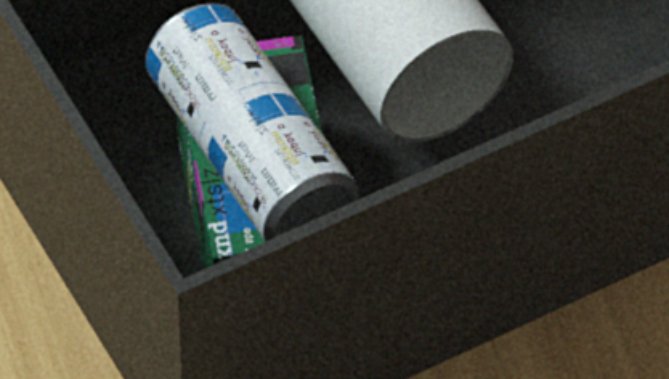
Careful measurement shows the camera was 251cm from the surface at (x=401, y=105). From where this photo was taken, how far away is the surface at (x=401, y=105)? 251cm
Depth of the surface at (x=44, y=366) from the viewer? Approximately 248cm
